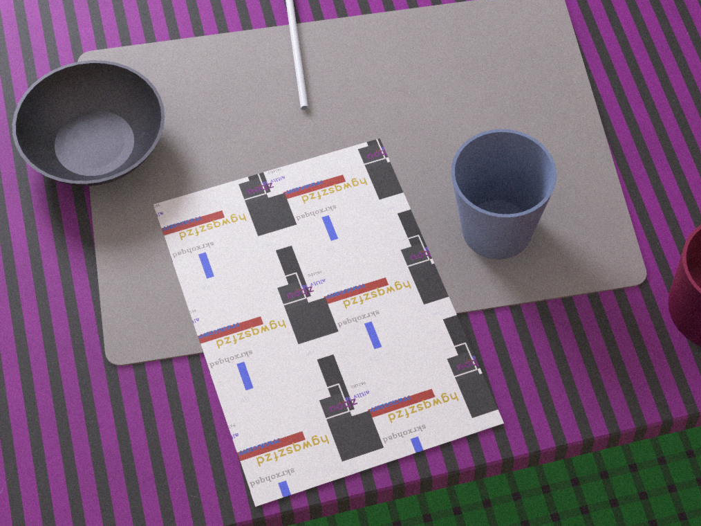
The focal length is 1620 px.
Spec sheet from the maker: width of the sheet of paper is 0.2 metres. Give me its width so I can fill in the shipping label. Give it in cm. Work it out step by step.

Real size = 20.0 cm (your figure)
There's nothing to calculate: the width is 20.0 cm.
